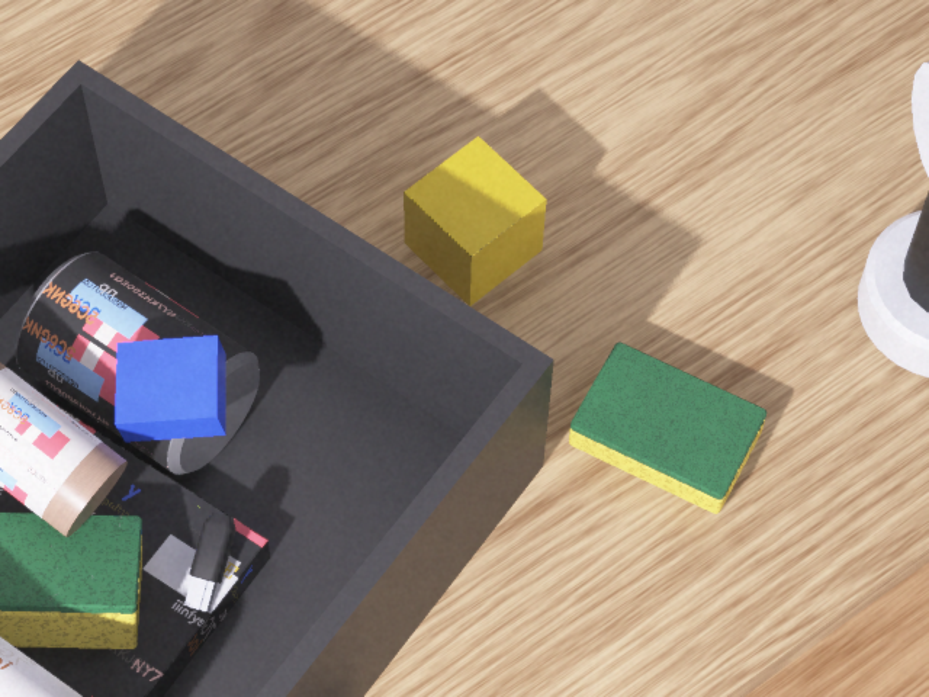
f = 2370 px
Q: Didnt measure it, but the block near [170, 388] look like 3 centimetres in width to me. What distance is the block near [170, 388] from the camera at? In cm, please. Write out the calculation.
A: Actual size ≈ 5.3 cm
Endpoints: (117, 392), (226, 385)
Size in pixels = √((226 − 117)² + (392 − 385)²) = 109 px
Depth = focal length × actual size ÷ size in pixels = 2370 × 5.3 ÷ 109 = 115.2 cm
